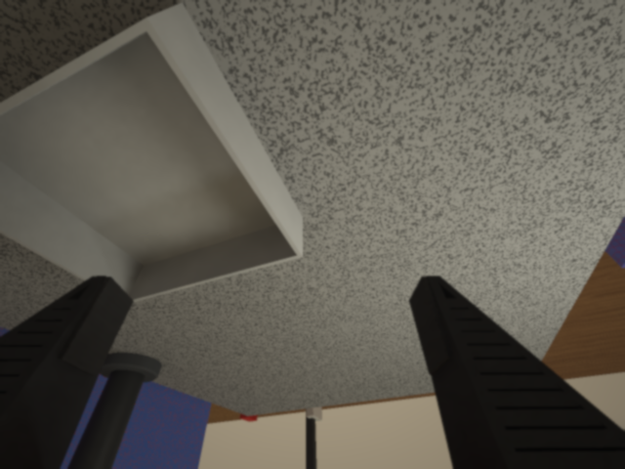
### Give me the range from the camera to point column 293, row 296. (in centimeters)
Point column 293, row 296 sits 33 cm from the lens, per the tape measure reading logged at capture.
33 cm.

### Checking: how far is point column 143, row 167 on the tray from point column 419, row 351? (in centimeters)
47.4 cm.

